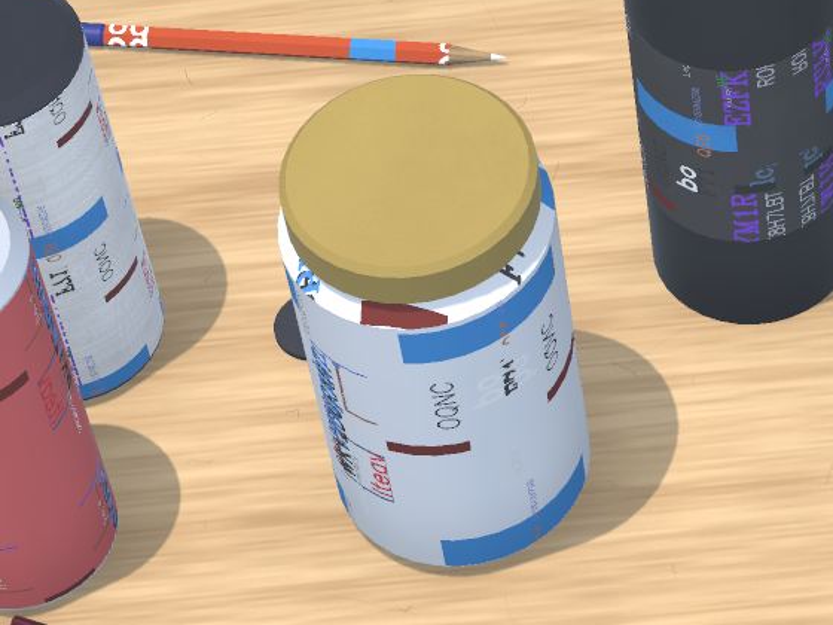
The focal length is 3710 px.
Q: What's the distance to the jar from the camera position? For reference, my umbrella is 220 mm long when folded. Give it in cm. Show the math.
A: Actual size ≈ 7.1 cm
Endpoints: (304, 352), (568, 288)
Size in the image = √((568 − 304)² + (352 − 288)²) = 272 px
Distance from the camera = focal length × actual size ÷ size in the image = 3710 × 7.1 ÷ 272 = 96.8 cm
